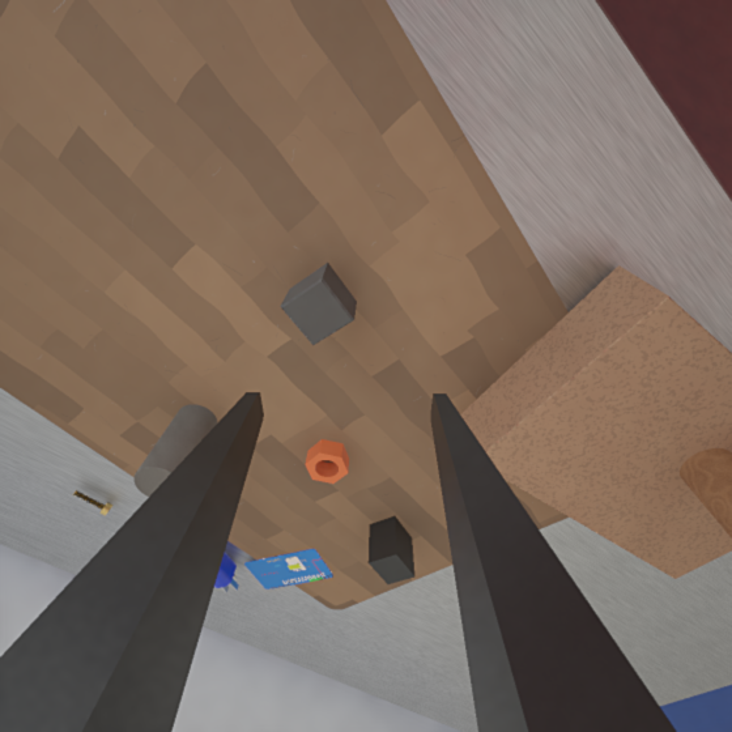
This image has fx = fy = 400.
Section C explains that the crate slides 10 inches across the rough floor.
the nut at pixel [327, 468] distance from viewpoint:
14 inches.
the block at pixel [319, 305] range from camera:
9.7 inches.
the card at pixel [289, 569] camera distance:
17.6 inches.
